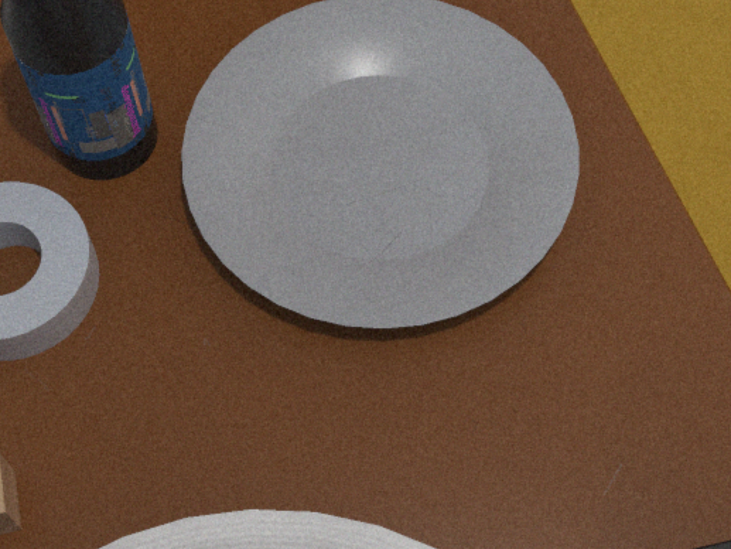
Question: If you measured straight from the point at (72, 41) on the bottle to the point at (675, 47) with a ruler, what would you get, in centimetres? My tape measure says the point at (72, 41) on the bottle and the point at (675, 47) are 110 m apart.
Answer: About 113 centimetres, going by the photo. Is 110 m a typo?

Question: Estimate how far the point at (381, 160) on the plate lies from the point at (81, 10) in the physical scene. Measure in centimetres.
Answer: 13.8 centimetres.

